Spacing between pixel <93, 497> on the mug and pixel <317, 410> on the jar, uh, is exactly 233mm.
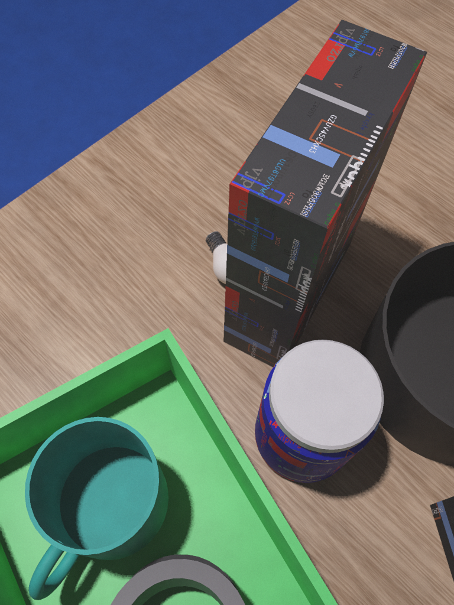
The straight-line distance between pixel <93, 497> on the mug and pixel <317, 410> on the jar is 233mm.
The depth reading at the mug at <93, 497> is 529mm.
